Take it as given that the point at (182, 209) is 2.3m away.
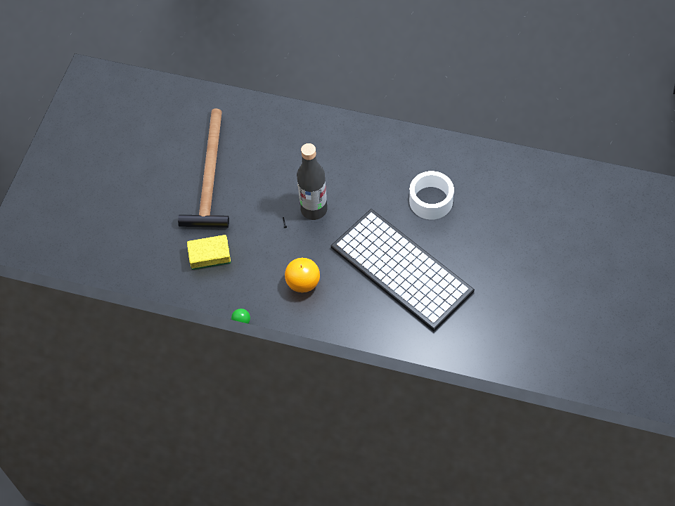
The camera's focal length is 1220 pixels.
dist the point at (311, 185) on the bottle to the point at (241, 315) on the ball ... 0.3m
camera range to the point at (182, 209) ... 2.3m
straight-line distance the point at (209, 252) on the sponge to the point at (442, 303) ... 0.4m
